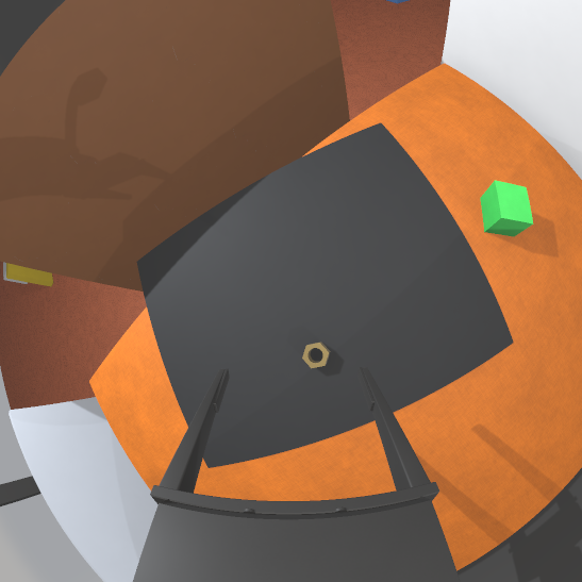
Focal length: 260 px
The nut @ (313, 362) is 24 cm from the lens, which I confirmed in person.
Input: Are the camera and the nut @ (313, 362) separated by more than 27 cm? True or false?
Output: false
